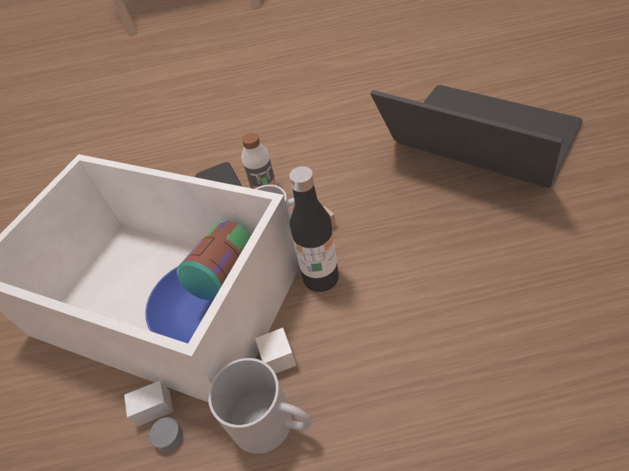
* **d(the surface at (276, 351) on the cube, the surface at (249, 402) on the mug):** 8 cm.
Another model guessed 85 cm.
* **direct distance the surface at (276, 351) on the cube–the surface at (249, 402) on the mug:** 8 cm.
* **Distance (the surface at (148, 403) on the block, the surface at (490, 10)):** 124.7 cm.
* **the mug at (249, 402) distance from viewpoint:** 66.9 cm.
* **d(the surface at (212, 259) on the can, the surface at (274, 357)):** 16.3 cm.
